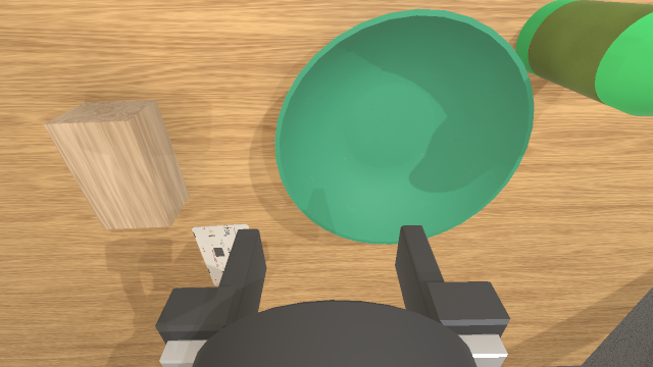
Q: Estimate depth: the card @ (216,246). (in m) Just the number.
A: 0.302
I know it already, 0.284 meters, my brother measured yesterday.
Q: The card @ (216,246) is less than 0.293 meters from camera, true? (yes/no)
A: yes
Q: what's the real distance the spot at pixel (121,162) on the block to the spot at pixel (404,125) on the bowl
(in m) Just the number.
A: 0.189
